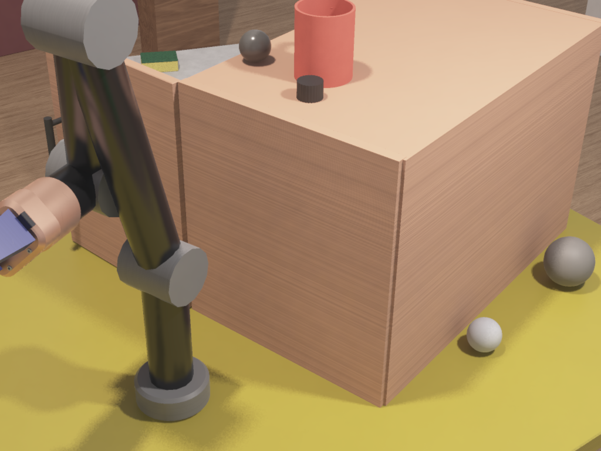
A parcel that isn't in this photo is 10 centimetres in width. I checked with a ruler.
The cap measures 3 centimetres across.
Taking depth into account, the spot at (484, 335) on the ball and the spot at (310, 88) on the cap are 39 centimetres apart.
